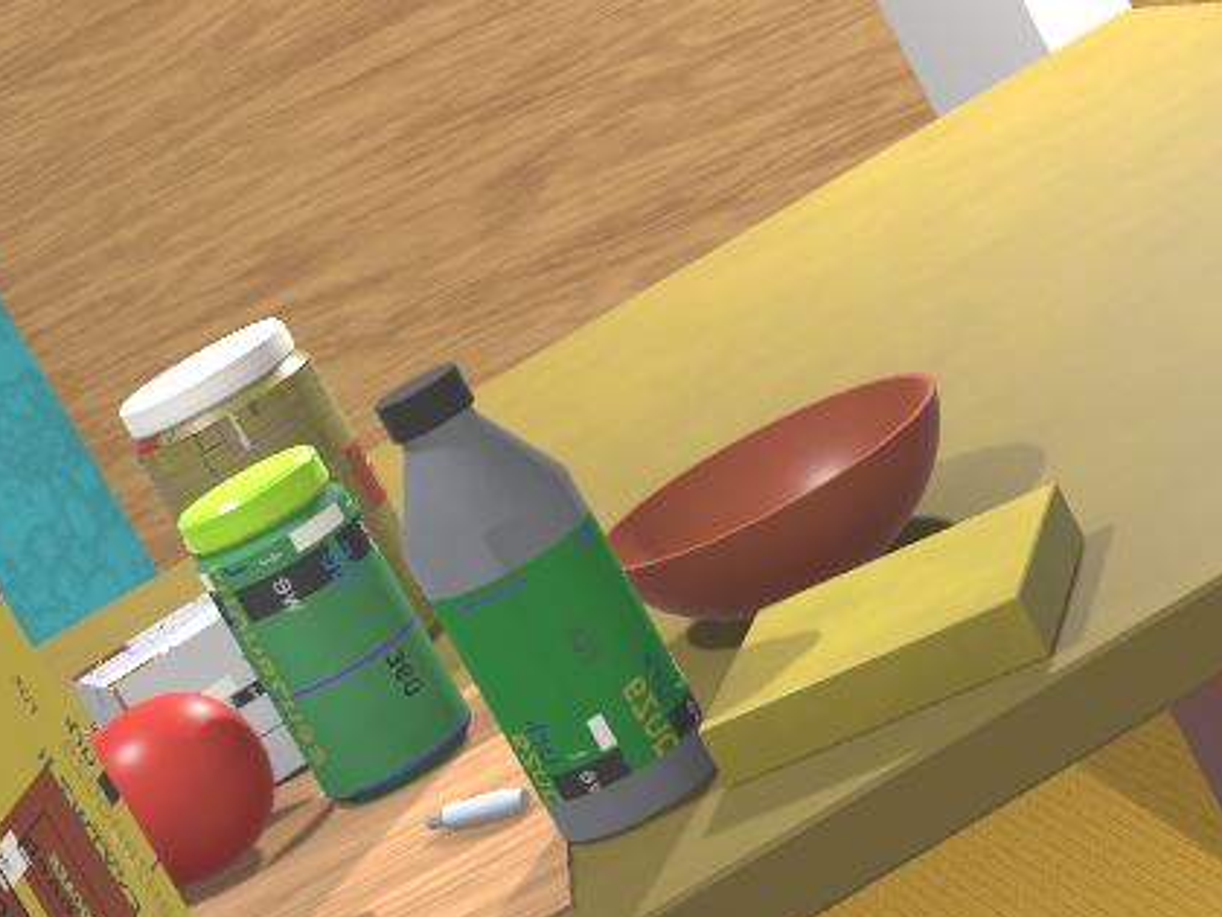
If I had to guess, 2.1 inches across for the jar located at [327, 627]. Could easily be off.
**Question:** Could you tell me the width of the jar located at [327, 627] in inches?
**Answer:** Around 2.4 inches

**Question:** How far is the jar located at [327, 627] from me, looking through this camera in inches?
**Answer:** Around 52.3 inches

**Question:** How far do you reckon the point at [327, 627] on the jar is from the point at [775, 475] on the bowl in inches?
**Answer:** Around 7.4 inches

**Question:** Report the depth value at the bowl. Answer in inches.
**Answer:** Around 54.1 inches

